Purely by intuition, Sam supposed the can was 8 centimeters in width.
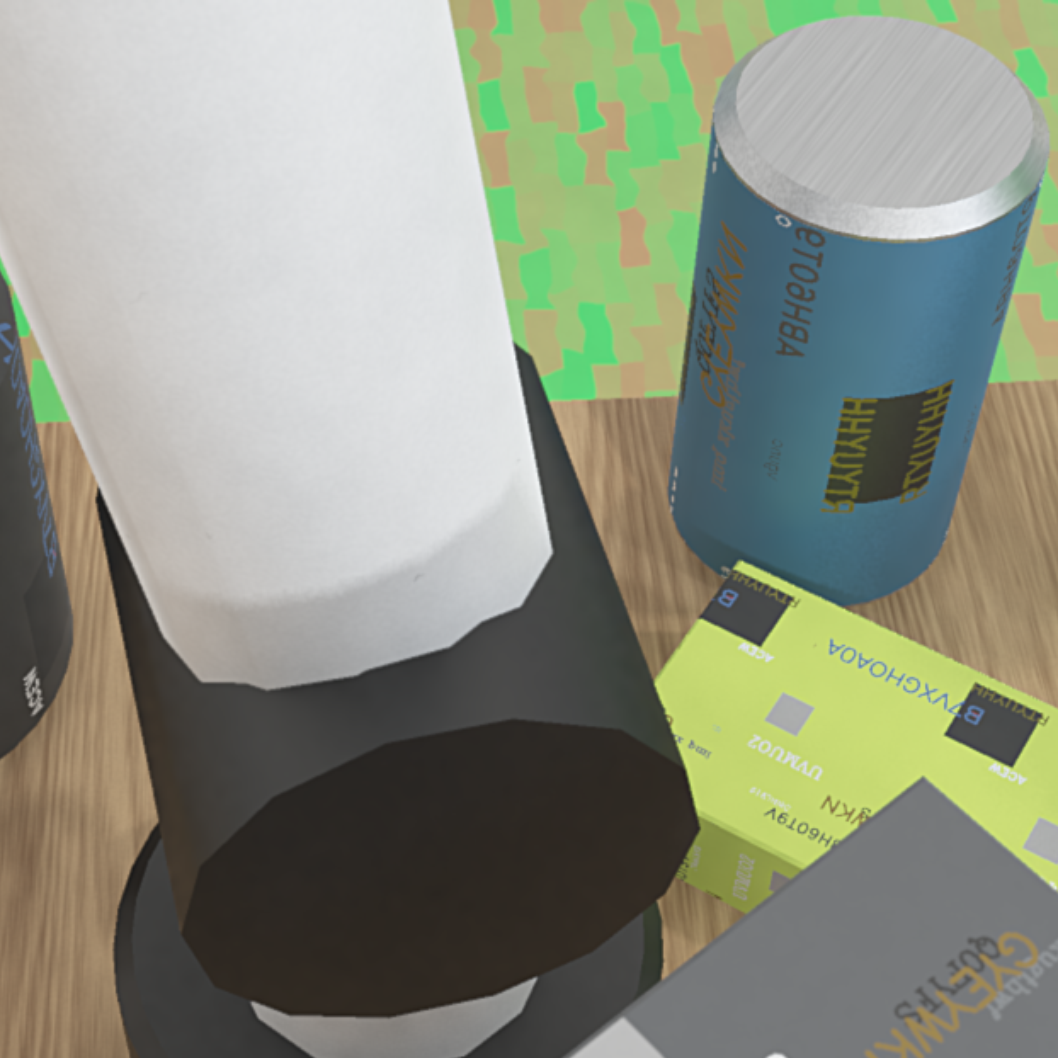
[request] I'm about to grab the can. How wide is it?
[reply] 6 centimeters
